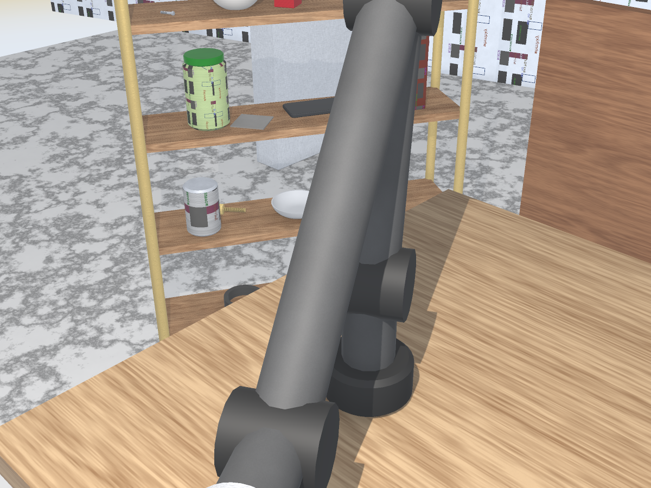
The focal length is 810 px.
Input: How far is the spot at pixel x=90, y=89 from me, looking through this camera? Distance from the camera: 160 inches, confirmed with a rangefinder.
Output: 160 inches
